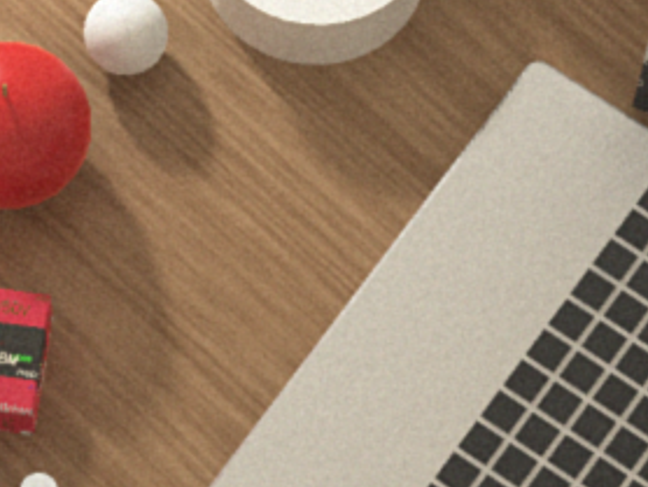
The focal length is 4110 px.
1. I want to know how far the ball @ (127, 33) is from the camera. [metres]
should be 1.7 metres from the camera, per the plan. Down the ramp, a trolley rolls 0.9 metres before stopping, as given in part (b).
1.98
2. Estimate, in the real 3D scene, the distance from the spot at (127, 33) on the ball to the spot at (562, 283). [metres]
0.24
